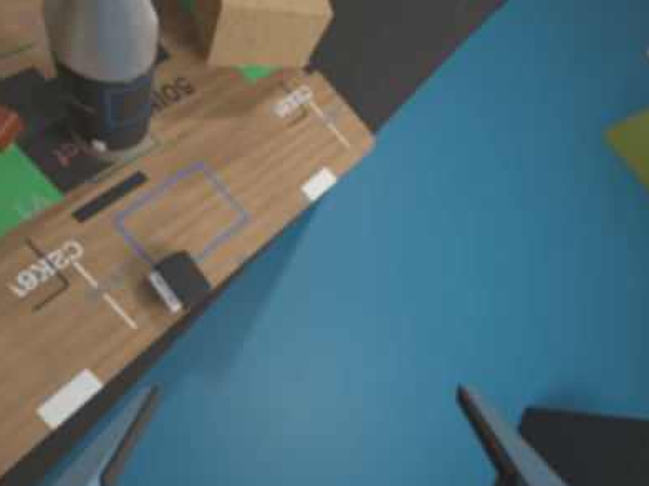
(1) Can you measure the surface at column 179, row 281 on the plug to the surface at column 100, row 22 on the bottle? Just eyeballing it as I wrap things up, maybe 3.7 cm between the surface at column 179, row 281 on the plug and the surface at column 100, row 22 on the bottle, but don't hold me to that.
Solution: ~14.2 cm.
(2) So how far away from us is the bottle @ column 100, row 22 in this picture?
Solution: ~15.9 cm.
